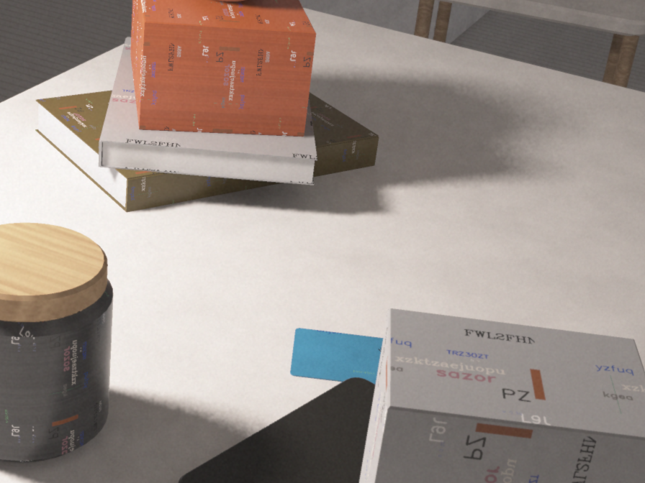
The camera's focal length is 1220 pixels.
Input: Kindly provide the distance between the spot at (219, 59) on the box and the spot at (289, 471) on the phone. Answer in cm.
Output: Around 36 cm
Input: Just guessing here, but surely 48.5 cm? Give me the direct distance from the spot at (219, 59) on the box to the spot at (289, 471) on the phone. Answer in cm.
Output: Around 36 cm
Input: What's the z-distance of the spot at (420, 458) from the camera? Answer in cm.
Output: Around 41.6 cm
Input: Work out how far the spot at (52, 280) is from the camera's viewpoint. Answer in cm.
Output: Around 59.7 cm
